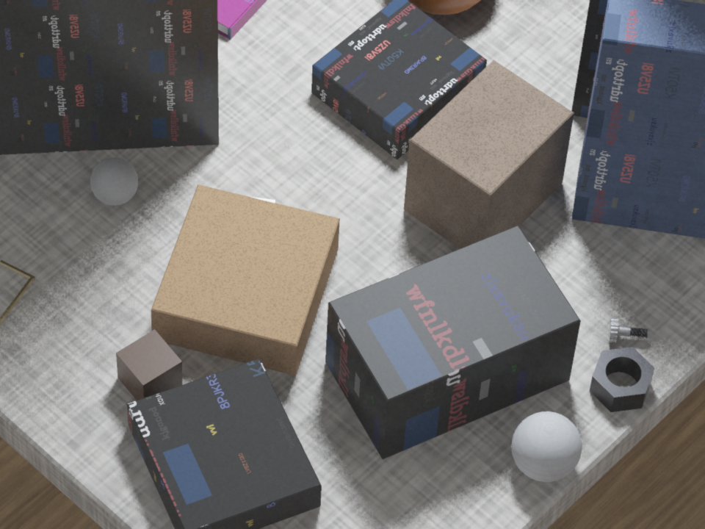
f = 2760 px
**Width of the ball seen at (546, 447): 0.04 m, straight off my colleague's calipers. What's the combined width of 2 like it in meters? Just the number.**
0.08

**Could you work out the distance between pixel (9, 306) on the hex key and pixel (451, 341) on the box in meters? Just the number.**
0.28

